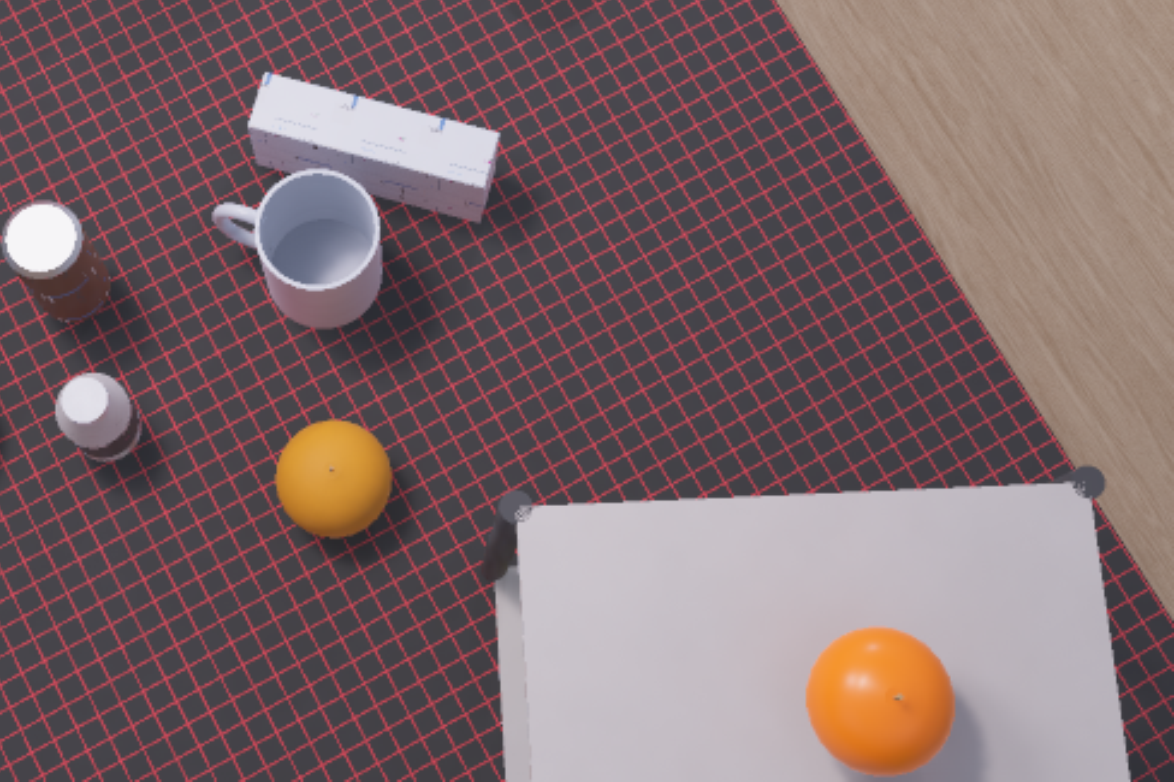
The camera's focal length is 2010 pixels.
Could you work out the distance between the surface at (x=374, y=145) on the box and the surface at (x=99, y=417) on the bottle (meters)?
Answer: 0.26 metres
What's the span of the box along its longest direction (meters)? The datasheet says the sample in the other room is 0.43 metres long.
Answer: 0.17 metres
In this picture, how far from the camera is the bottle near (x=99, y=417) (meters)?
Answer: 1.31 metres
